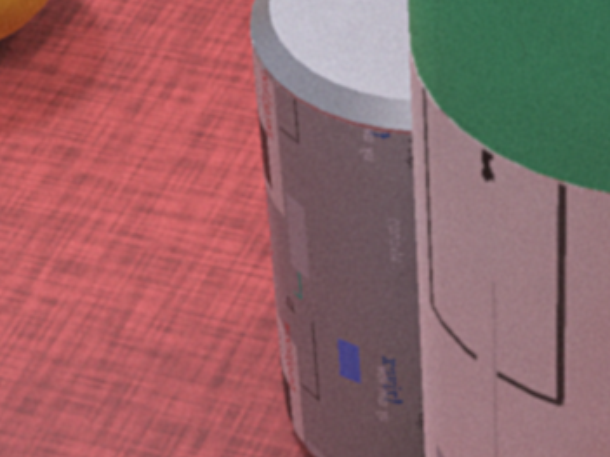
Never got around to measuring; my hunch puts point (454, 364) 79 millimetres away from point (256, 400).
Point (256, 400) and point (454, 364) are 145 millimetres apart.
